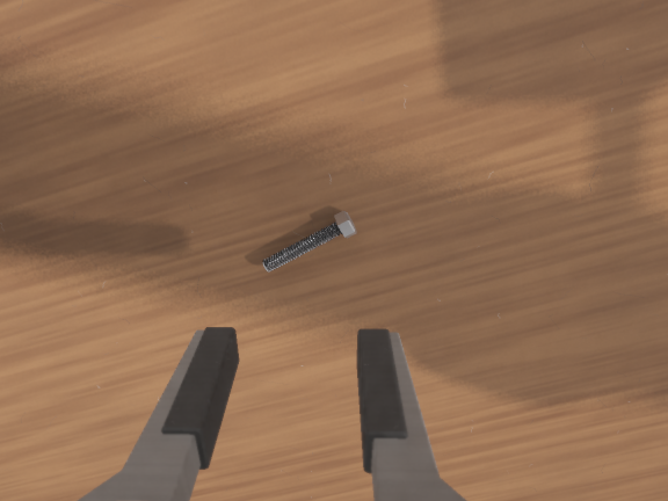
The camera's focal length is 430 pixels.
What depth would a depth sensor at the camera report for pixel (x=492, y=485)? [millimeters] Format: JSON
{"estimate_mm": 235}
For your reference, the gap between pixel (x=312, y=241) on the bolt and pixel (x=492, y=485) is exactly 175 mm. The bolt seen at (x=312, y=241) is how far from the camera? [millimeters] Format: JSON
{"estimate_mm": 167}
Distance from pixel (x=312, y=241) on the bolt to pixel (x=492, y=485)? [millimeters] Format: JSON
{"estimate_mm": 175}
